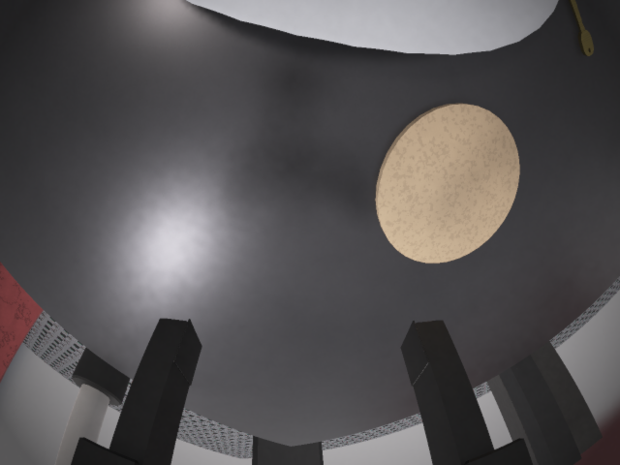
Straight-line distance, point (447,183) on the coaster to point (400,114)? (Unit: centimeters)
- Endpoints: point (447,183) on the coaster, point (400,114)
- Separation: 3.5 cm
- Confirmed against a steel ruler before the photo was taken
3.5 cm
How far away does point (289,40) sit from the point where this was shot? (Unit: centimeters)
7 cm
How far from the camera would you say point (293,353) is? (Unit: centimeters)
15.7 cm
